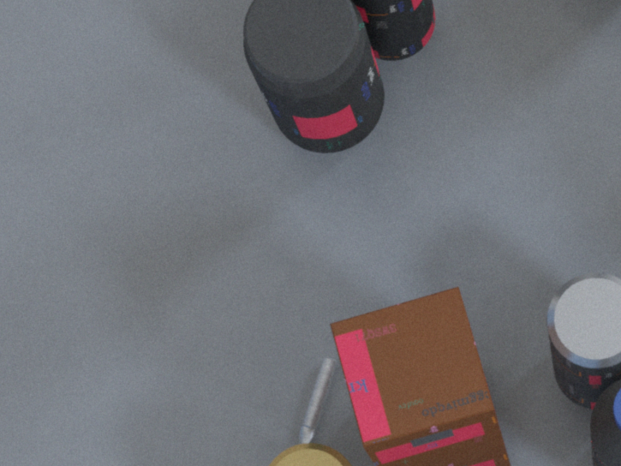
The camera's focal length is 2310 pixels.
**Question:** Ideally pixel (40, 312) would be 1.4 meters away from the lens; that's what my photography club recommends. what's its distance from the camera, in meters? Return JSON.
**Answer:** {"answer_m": 1.425}

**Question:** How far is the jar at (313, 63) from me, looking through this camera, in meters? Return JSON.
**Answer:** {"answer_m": 1.299}

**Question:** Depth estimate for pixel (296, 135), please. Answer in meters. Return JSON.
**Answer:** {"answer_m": 1.398}

